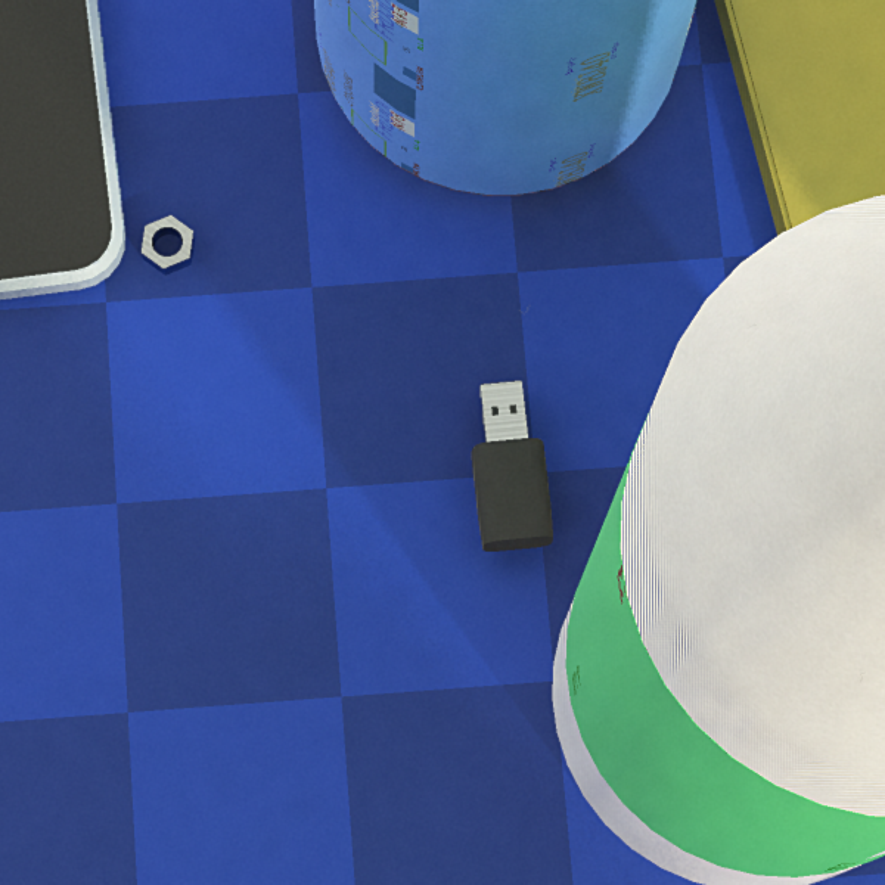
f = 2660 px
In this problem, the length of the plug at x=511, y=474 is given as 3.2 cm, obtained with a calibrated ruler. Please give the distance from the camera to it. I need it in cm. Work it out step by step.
Actual size = 3.2 cm (your figure)
Opposite edges: (500, 383), (518, 547)
Apparent size = √((518 - 500)² + (547 - 383)²) = 165 px
Depth = focal length × actual size / apparent size = 2660 × 3.2 / 165 = 51.6 cm
